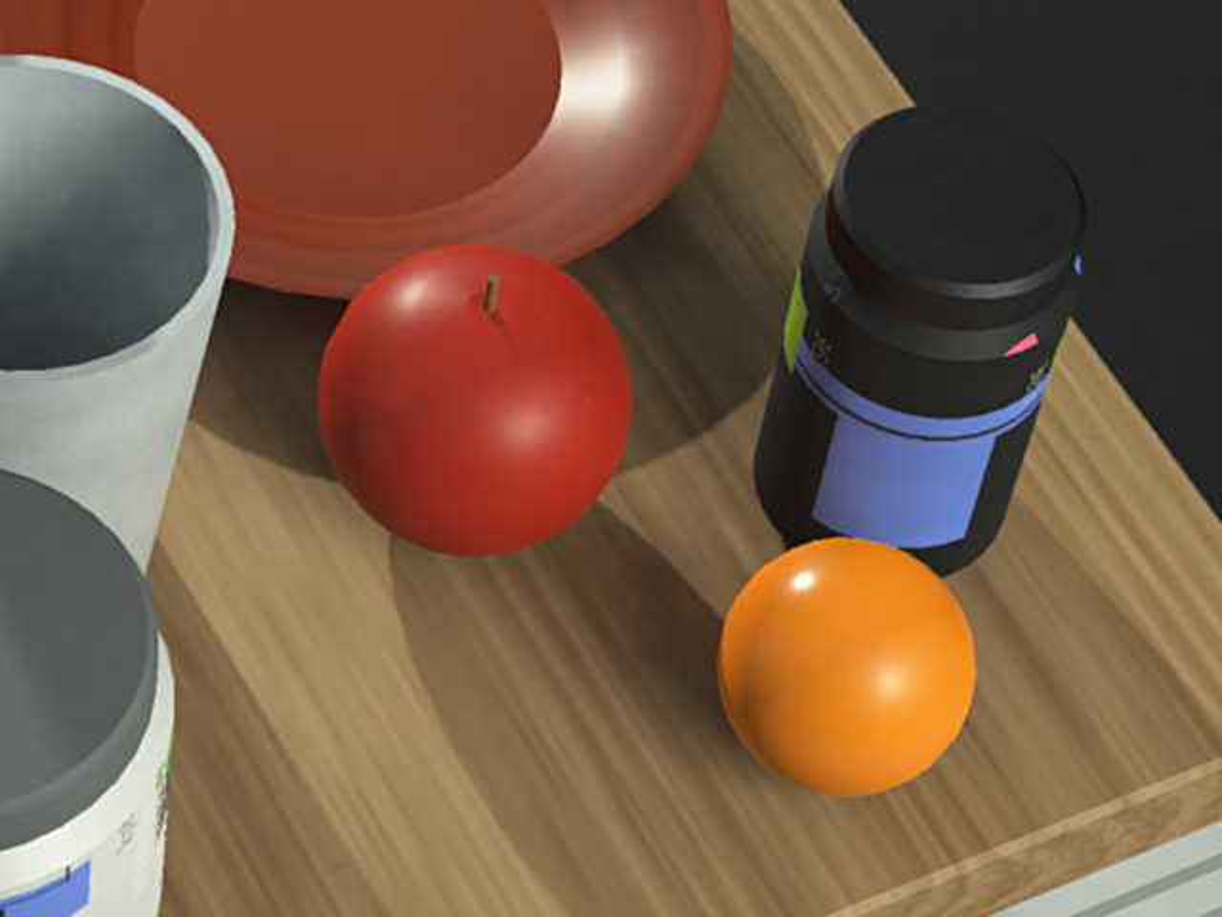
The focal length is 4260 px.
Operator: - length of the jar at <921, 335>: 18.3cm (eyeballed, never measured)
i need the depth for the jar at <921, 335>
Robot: 91.6cm
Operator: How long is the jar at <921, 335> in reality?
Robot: 10.3cm
